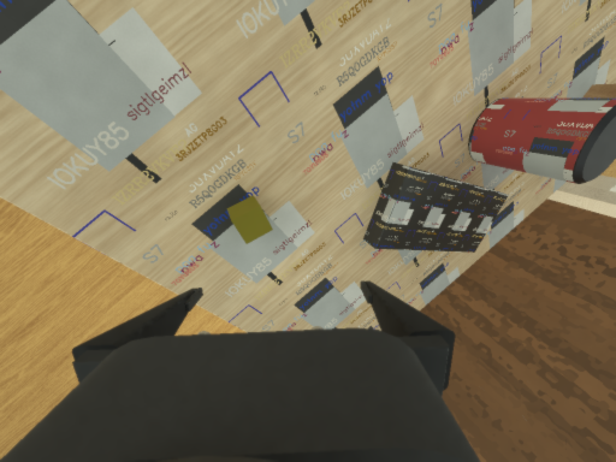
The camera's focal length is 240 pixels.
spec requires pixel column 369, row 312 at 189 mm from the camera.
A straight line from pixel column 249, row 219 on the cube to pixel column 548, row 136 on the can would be 287 mm long.
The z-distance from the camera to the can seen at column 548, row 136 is 226 mm.
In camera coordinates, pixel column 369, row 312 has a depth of 380 mm.
